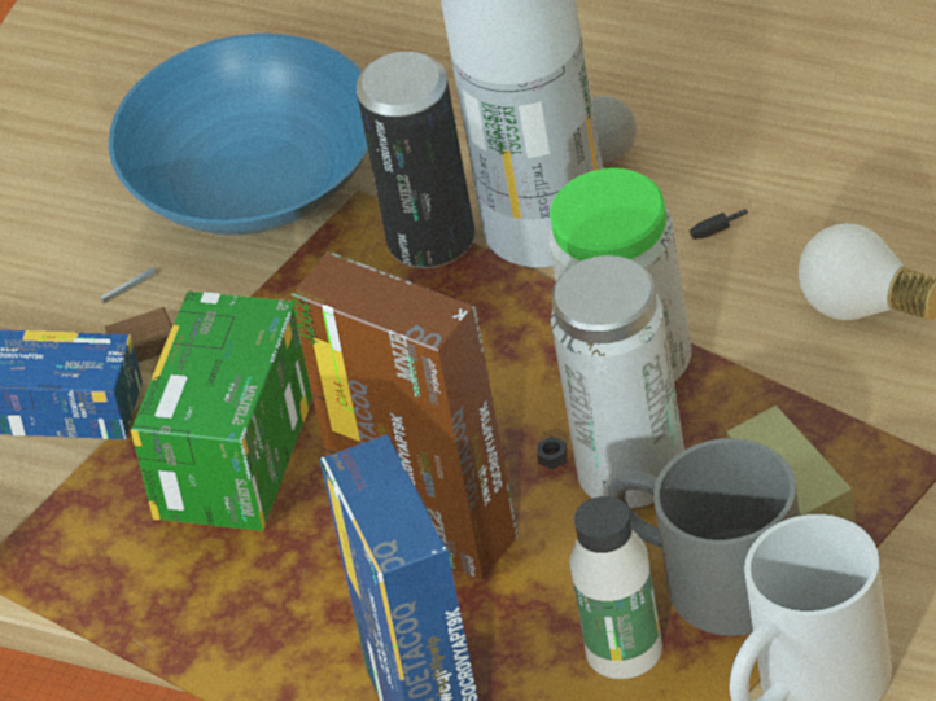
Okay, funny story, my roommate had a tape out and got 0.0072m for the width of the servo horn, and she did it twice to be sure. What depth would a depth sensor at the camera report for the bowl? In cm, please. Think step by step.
Actual span ≈ 15.3 cm
Edges: (108, 145), (362, 124)
Apparent span = √((362 − 108)² + (145 − 124)²) = 255 px
Focal length ≈ 5770 px
Distance from the camera = focal length × actual span / apparent span = 5770 × 15.3 / 255 = 346.2 cm
